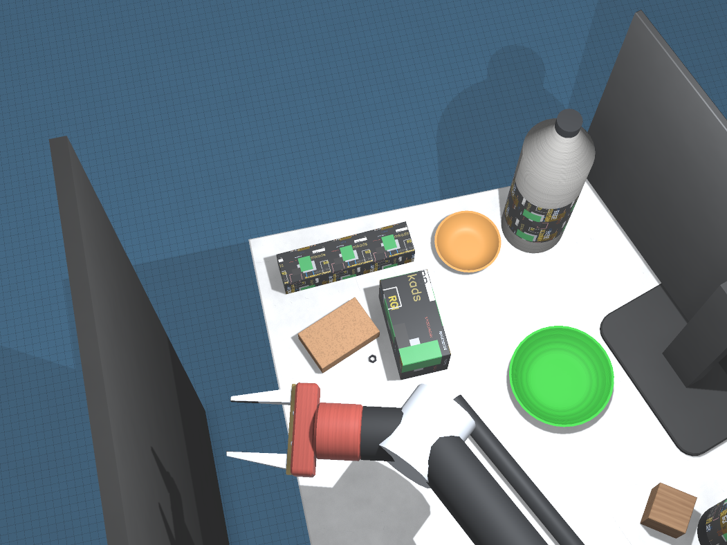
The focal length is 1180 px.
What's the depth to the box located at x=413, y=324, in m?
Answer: 1.54
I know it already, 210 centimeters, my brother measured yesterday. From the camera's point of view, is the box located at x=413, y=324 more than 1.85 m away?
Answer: Yep
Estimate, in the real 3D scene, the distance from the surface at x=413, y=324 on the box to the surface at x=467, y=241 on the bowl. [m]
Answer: 0.24
